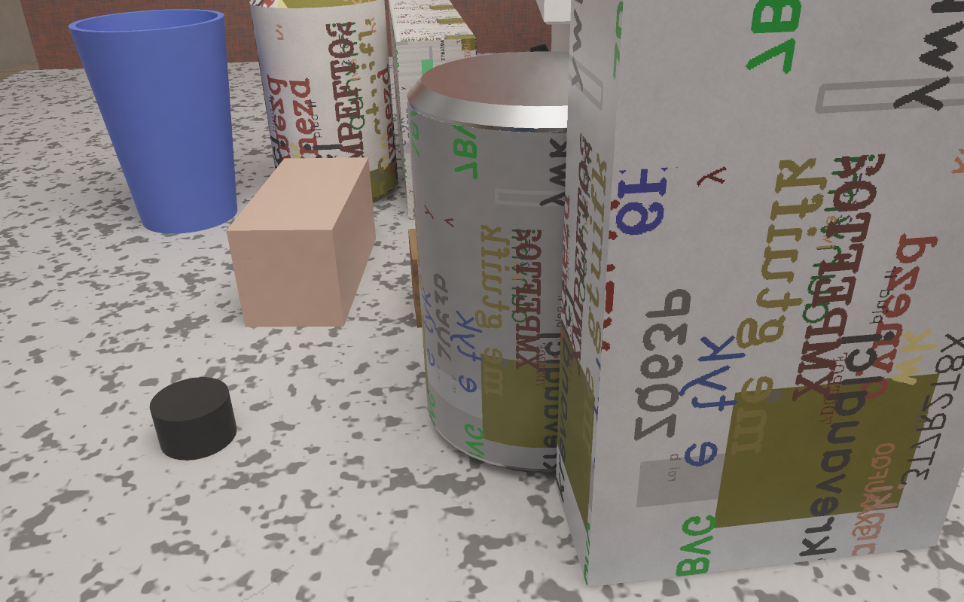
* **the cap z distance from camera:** 0.234 meters
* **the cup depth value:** 0.364 meters
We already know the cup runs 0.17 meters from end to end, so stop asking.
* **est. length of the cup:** 0.17 meters
